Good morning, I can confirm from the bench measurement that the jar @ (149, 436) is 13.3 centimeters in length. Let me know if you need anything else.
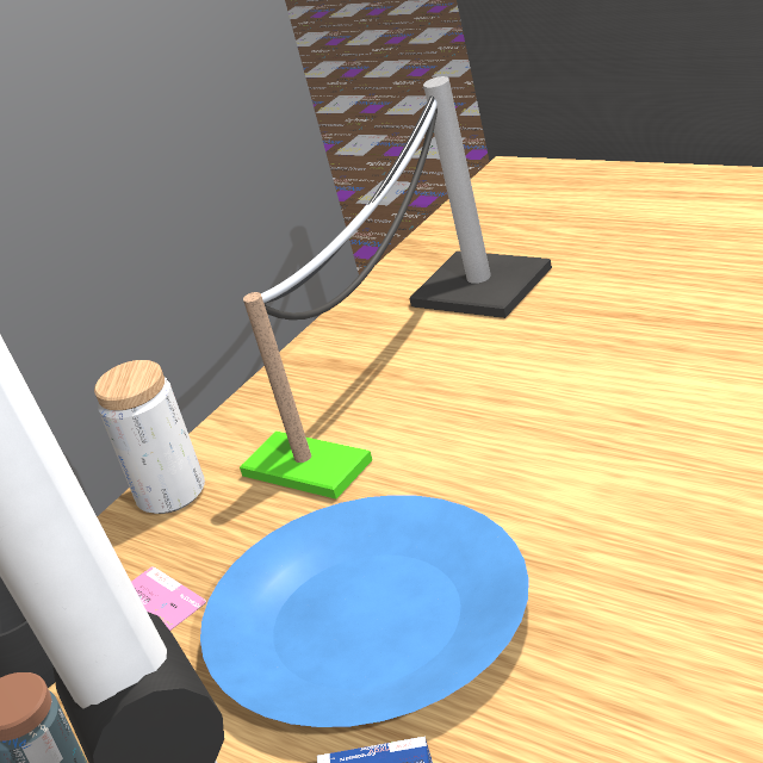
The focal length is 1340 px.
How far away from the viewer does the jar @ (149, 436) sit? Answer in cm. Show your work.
Physical size = 13.3 cm (as stated)
Edges: (121, 365), (178, 508)
Apparent size = √((178 − 121)² + (508 − 365)²) = 154 px
Depth = focal length × physical size ÷ apparent size = 1340 × 13.3 ÷ 154 = 115.7 cm
